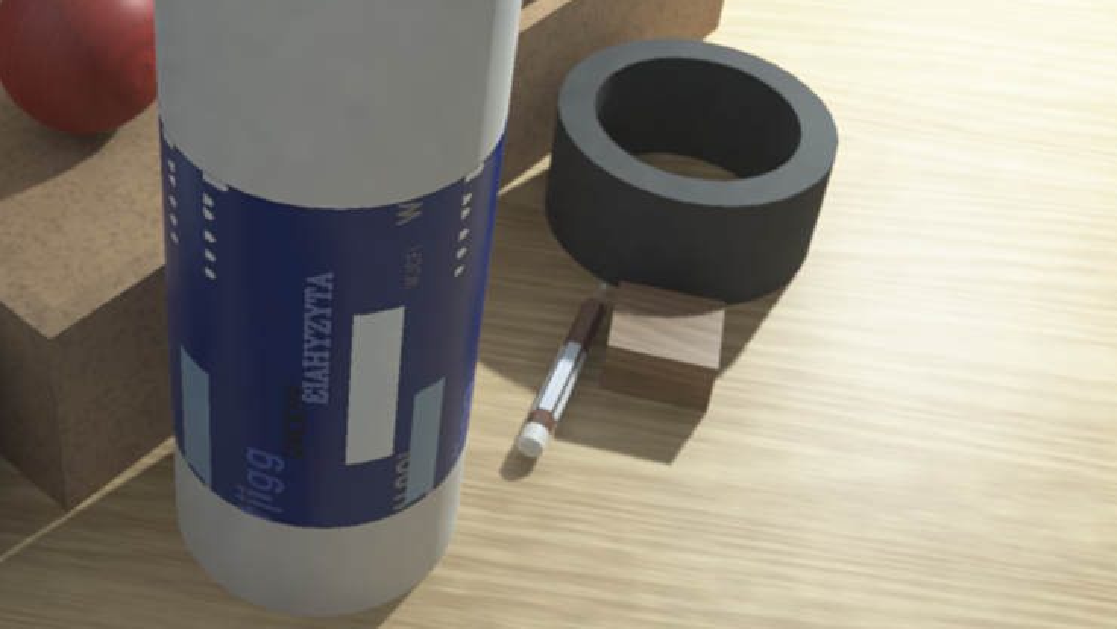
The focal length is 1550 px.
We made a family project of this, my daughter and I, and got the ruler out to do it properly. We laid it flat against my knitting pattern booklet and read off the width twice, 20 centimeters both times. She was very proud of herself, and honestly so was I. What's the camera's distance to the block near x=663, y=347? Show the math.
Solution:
Real span ≈ 3.6 cm
Edges: (608, 335), (718, 358)
Span in pixels = √((718 − 608)² + (358 − 335)²) = 112 px
Depth = focal length × real span / span in pixels = 1550 × 3.6 / 112 = 49.8 cm
